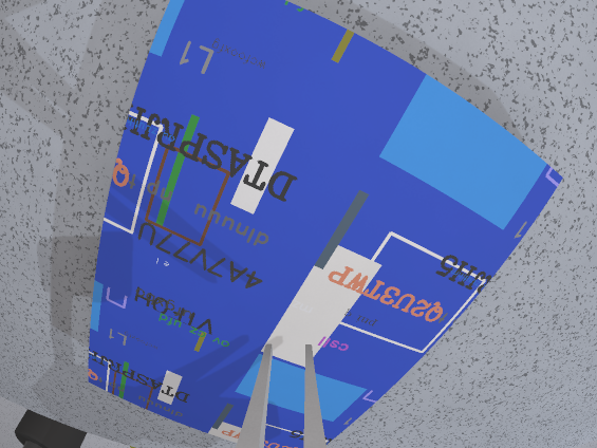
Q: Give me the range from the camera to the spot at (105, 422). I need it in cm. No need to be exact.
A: 27cm.
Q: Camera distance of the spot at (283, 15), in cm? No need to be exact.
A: 10cm.
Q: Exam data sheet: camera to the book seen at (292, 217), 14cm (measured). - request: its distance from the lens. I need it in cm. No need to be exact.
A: 14cm.
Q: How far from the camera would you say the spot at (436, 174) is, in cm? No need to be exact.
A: 13cm.
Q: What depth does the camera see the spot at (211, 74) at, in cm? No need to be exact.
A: 12cm.
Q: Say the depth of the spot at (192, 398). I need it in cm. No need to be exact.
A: 20cm.
